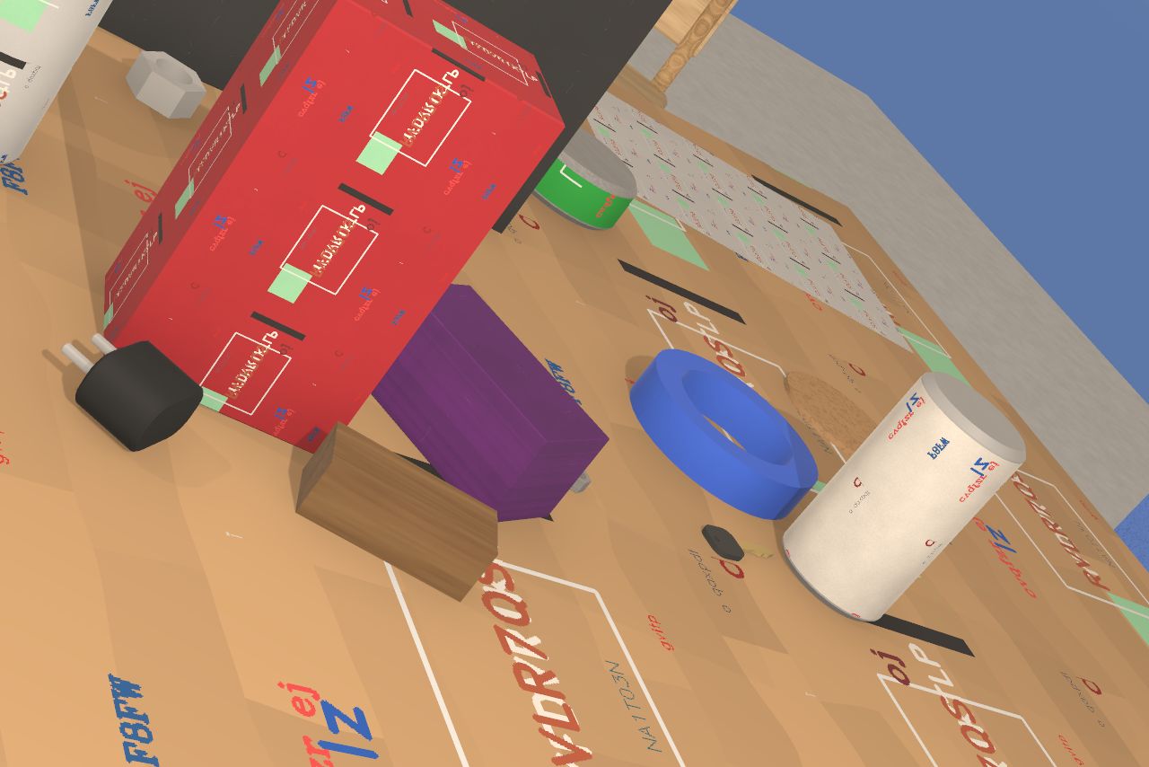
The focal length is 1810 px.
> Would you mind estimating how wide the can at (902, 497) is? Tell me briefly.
6.5 cm wide.
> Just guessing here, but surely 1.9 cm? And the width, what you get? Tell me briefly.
The can at (902, 497): about 6.5 cm.
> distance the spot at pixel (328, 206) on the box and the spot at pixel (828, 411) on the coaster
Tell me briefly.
About 56.6 cm, straight-line.
